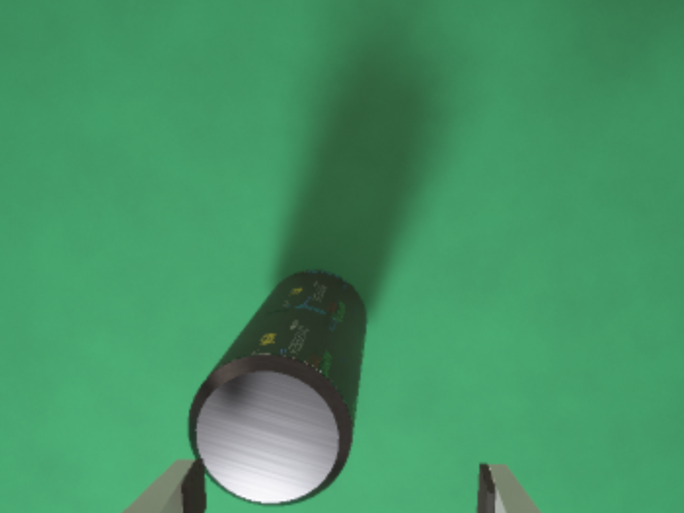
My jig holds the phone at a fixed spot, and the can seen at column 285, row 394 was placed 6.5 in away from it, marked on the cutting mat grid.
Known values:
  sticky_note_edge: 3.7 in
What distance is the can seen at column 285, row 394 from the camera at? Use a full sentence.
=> The range from the camera to the can seen at column 285, row 394 is 6.5 in.
